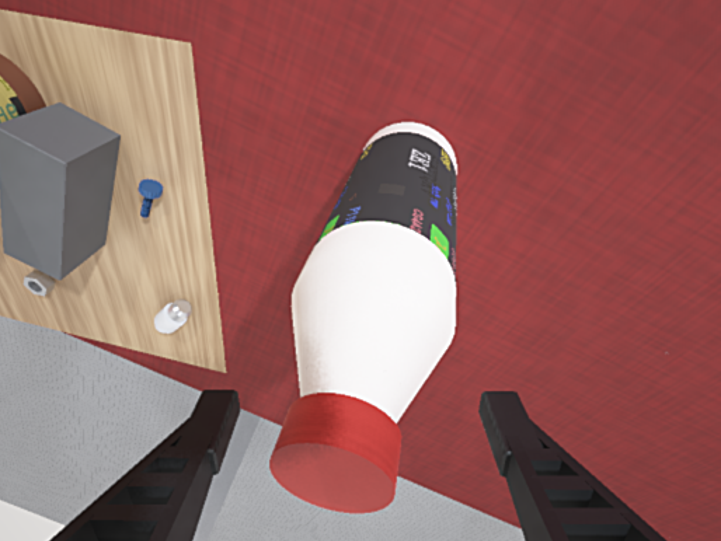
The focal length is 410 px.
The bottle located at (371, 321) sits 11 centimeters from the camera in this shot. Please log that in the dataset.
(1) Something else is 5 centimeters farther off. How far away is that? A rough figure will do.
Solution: 16 centimeters
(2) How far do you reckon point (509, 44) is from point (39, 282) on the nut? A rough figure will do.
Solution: approximately 38 centimeters
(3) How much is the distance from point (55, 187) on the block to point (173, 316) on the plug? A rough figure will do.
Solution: approximately 13 centimeters
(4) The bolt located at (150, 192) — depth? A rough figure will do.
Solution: approximately 26 centimeters
